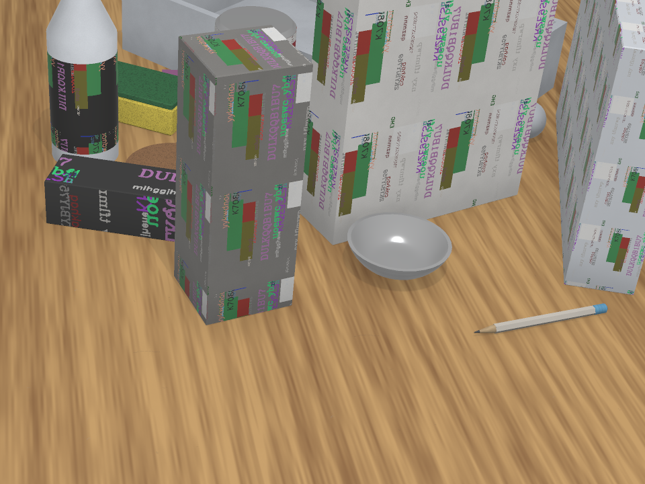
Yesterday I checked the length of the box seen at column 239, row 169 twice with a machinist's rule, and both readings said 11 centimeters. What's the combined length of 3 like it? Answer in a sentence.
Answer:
That comes to 33 centimeters.
